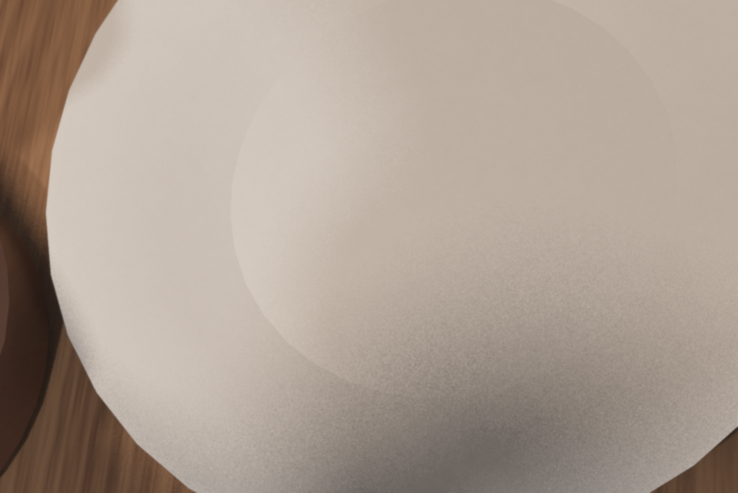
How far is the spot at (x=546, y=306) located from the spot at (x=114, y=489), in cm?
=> 12.6 centimetres
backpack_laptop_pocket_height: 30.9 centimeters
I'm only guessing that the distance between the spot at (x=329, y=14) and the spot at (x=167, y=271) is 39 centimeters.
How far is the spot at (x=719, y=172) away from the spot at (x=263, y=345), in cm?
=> 12.9 centimetres
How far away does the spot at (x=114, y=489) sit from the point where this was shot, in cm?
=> 45.3 centimetres
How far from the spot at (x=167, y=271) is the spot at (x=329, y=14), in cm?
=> 9.1 centimetres
